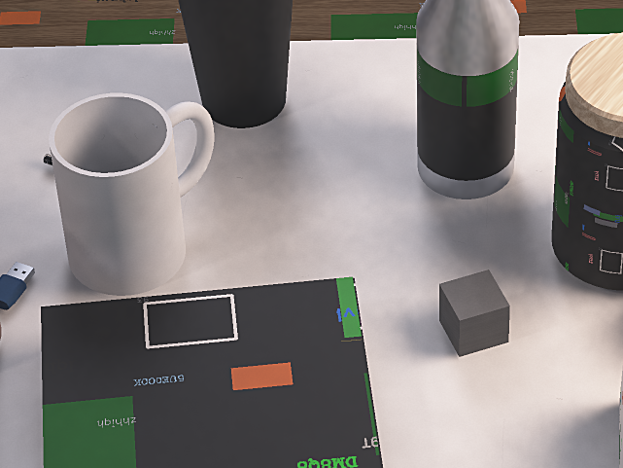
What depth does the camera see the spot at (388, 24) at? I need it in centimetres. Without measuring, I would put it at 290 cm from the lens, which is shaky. 243.6
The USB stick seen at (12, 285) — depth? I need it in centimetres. 126.4
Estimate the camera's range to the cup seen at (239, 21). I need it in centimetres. 129.1
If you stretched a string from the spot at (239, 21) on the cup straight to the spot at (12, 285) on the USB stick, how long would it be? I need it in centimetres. 19.6
